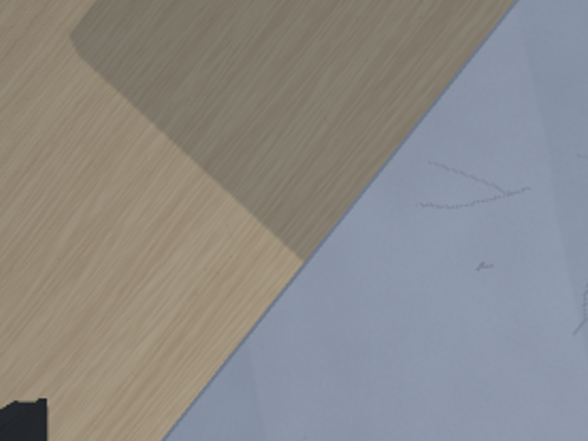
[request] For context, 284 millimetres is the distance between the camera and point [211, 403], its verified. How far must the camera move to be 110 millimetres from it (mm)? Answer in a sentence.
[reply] Going by the figure you gave, it's 174 millimetres.
